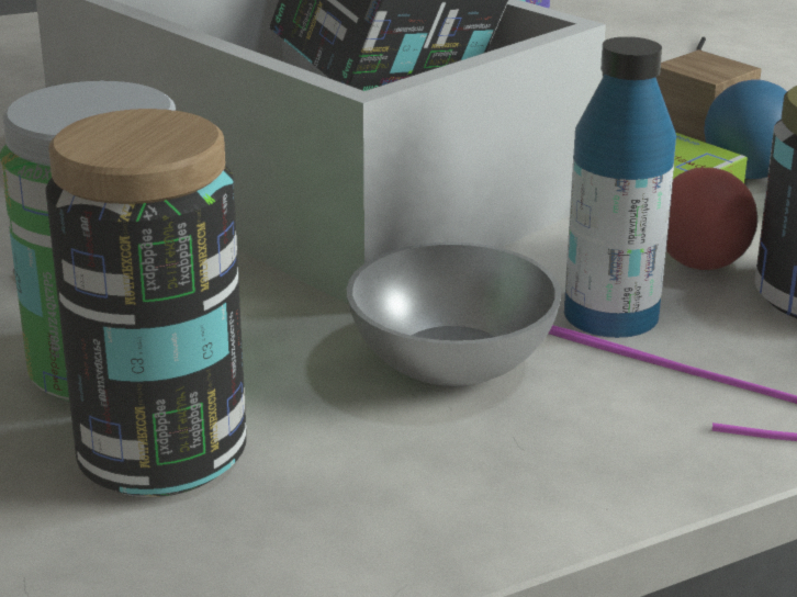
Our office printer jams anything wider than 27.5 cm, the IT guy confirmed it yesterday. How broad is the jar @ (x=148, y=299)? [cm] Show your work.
Distance from the camera ≈ 55.6 cm
Edge pixels: (59, 308), (239, 297)
Size in pixels = √((239 - 59)² + (308 - 297)²) = 180 px
Focal length ≈ 1360 px
True size = distance from the camera · size in pixels / focal length = 55.6 · 180 / 1360 = 7.4 cm
